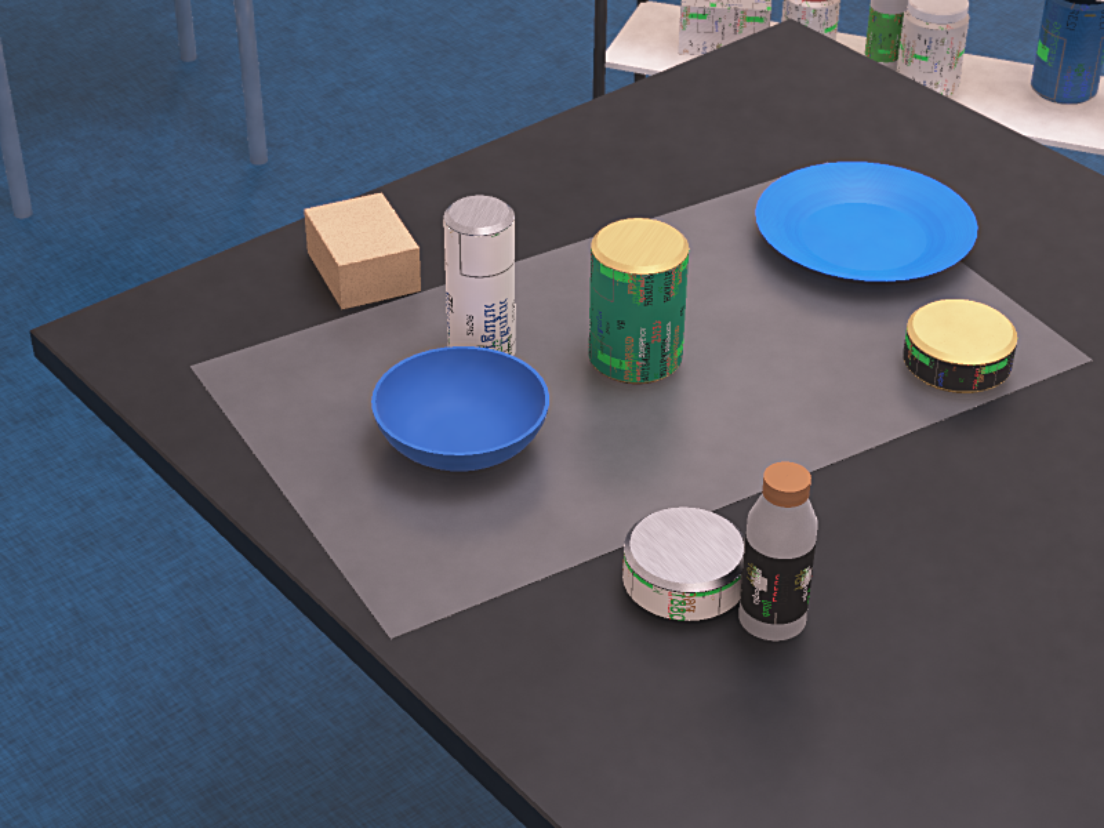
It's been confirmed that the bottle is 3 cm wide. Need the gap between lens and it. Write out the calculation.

True size ≈ 3.0 cm, as given
Edges: (745, 547), (813, 554)
Size in the image = √((813 - 745)² + (554 - 547)²) = 68 px
Focal length ≈ 1960 px
Depth = focal length × true size / size in the image = 1960 × 3.0 / 68 = 86.5 cm
